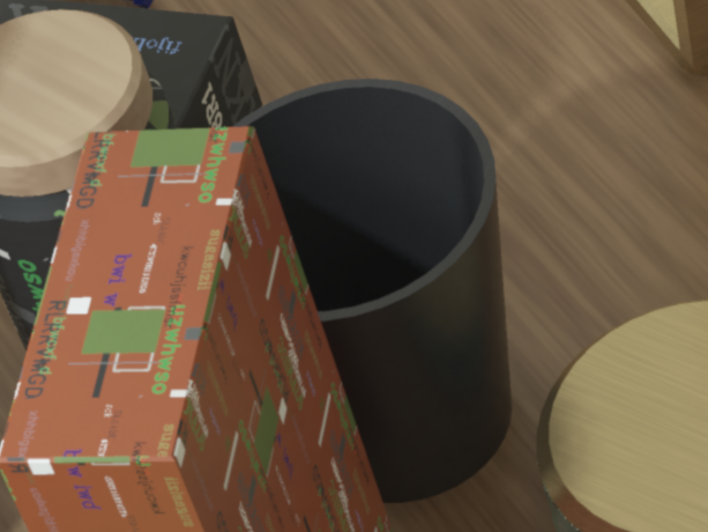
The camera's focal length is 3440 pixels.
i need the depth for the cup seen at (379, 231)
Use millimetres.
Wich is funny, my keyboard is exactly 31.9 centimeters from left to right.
929 mm

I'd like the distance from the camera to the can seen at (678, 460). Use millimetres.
864 mm

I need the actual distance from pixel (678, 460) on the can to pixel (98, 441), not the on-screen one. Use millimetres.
193 mm

